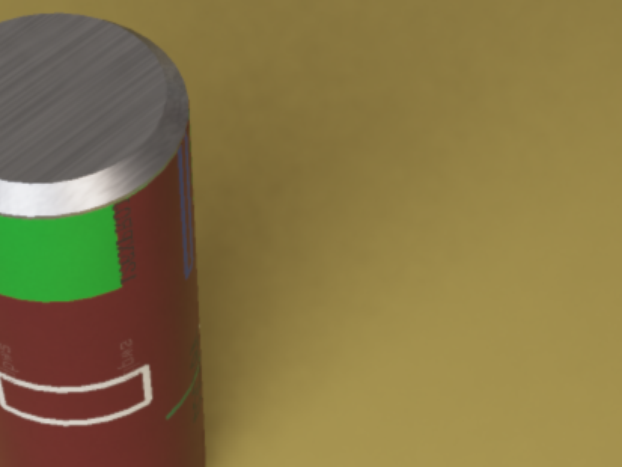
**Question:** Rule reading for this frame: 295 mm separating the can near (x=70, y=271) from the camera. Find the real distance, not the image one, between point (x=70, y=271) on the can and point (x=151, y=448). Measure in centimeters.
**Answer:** Straight line: 7 centimetres.

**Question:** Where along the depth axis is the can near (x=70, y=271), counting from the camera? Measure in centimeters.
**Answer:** You said it's 29.5 centimetres.

